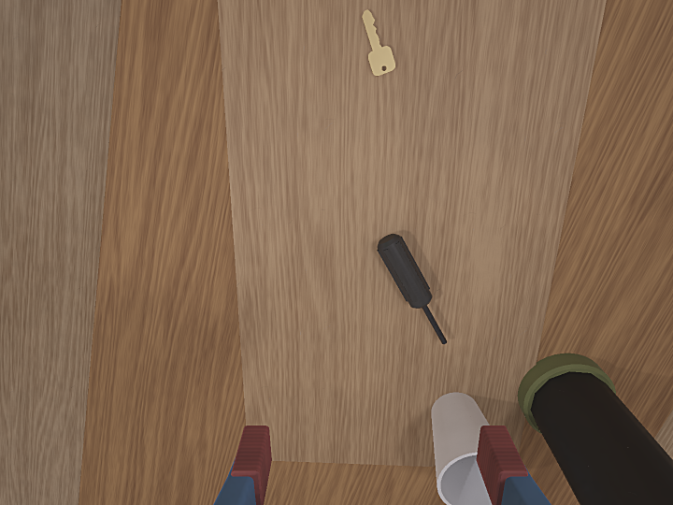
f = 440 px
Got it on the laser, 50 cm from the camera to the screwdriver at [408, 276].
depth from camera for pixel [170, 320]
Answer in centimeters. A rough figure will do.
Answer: 57 cm
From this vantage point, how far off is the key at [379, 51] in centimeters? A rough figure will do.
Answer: 45 cm
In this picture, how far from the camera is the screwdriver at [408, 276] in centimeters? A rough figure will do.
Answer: 50 cm
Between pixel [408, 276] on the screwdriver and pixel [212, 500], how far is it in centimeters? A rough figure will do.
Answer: 47 cm
